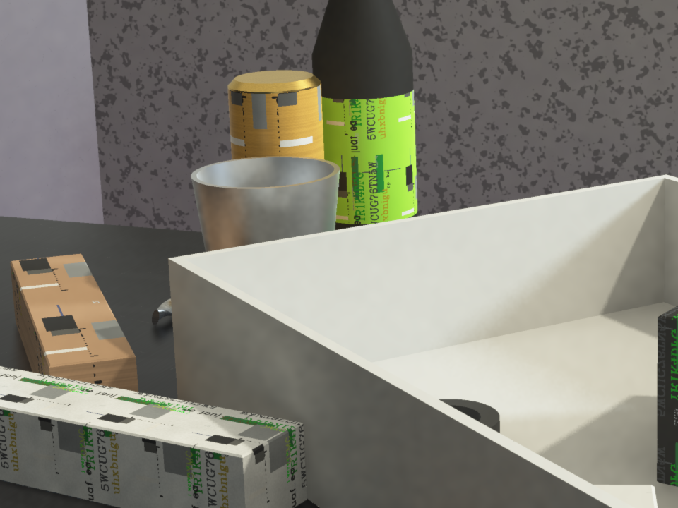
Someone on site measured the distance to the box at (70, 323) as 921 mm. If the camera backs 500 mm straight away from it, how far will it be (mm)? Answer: 1421
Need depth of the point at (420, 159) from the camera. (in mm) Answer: 1555
